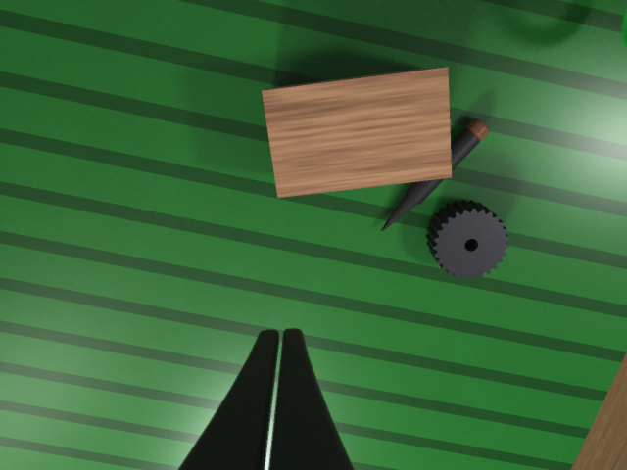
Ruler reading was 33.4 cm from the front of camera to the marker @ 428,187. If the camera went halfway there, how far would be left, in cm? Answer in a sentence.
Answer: That comes to 16.7 cm.
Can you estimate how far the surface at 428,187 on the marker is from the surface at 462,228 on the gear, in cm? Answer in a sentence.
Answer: Between the surface at 462,228 on the gear and the surface at 428,187 on the marker, the distance is 3.7 cm.
